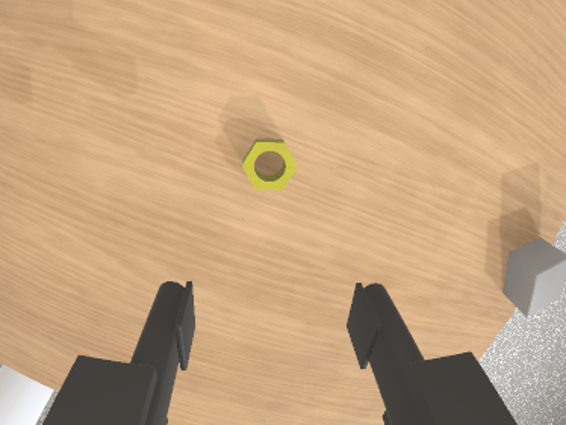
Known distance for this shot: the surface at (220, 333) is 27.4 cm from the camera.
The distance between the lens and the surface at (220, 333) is 27.4 cm.
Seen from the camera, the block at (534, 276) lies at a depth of 23.8 cm.
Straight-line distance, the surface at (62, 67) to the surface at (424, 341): 39.5 cm.
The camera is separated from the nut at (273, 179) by 21.8 cm.
